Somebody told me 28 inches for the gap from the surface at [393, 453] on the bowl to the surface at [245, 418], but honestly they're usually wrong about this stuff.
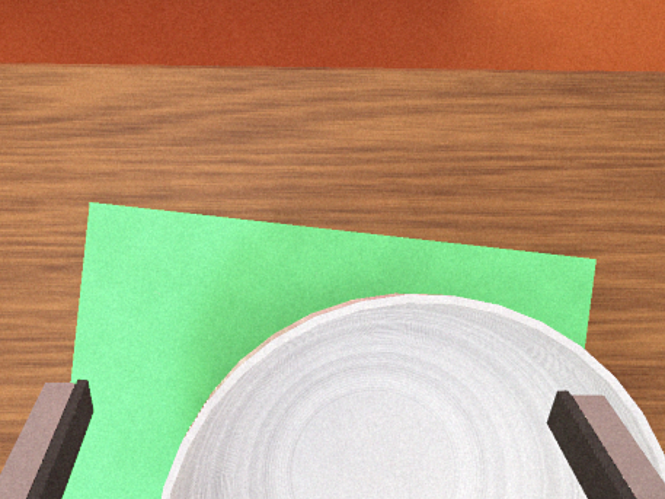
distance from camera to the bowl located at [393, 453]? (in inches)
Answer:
Roughly 11.7 inches.
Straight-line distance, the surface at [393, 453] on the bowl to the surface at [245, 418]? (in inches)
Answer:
Somewhere around 3.2 inches.
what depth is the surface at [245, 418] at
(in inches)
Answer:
Looks like 10.4 inches.
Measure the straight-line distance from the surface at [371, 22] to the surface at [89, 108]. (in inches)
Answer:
I'd say 31.5 inches.
